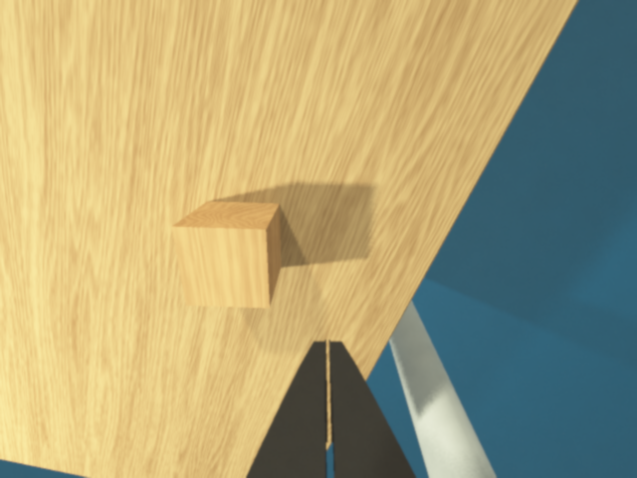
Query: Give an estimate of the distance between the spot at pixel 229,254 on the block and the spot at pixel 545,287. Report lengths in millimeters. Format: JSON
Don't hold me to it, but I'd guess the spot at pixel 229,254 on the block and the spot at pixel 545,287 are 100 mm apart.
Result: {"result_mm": 1541}
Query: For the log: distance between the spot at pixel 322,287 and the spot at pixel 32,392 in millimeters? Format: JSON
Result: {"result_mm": 259}
